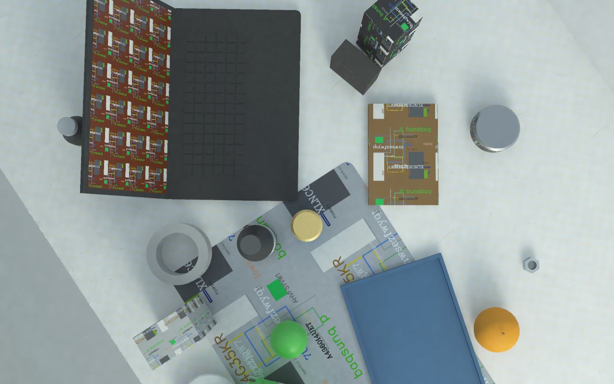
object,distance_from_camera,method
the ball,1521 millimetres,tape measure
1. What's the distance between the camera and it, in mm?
1521 millimetres
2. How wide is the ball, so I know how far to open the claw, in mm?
85 millimetres
